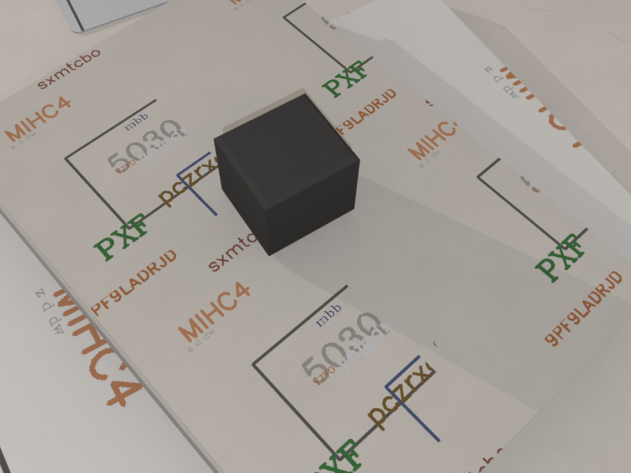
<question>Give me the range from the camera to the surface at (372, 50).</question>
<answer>287 millimetres.</answer>
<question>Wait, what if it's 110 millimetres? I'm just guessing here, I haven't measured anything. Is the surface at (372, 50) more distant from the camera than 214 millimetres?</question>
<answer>Yes.</answer>
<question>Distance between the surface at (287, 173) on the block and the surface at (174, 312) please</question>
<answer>52 millimetres.</answer>
